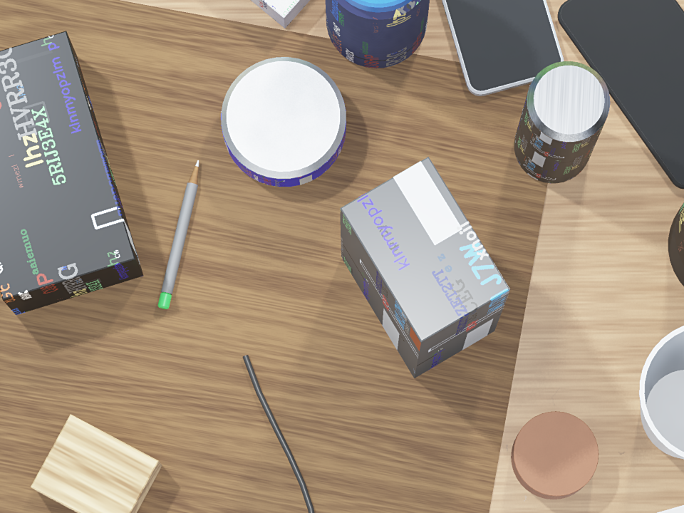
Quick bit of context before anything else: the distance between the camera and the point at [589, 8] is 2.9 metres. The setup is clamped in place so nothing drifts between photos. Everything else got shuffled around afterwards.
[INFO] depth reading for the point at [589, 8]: 2.9 metres
